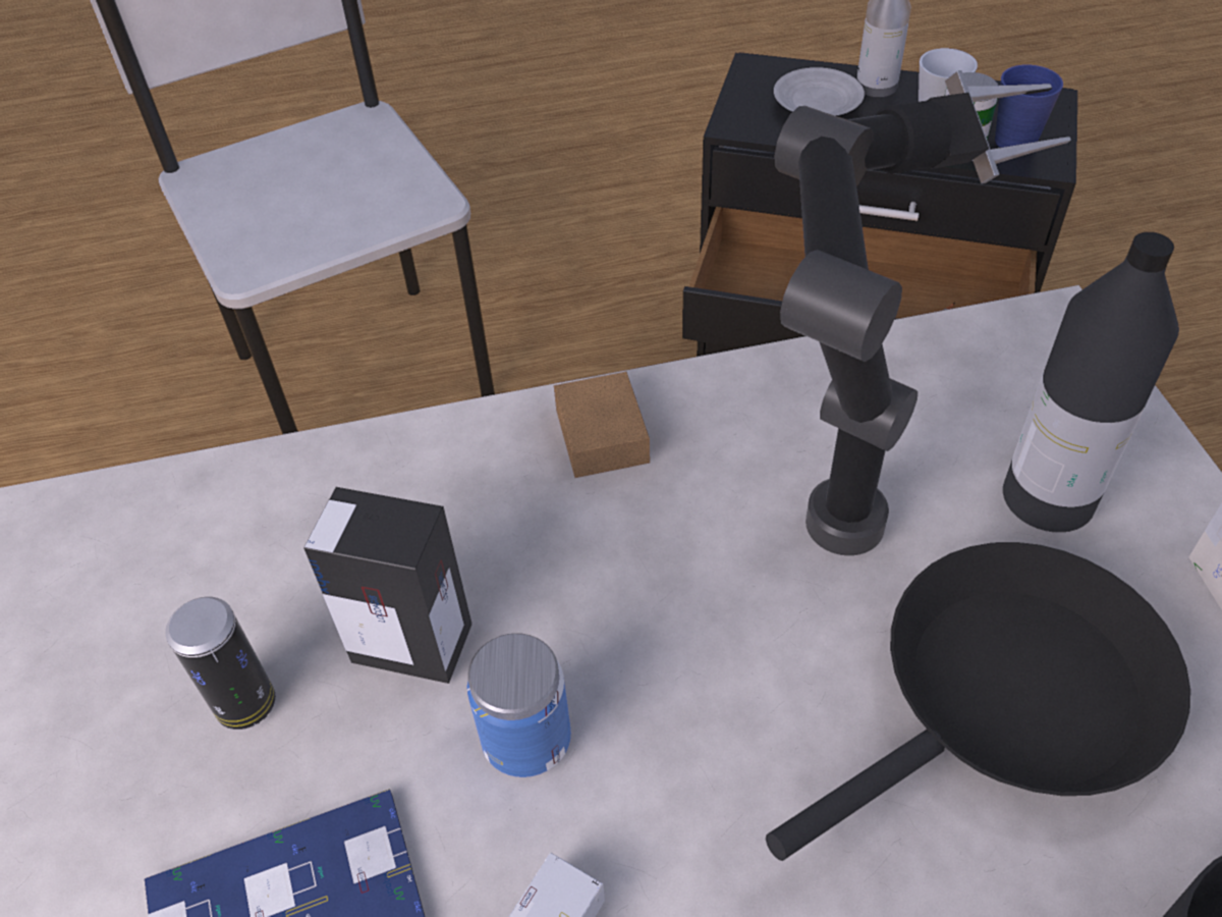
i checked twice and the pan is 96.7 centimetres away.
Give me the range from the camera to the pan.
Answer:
96.7 centimetres.
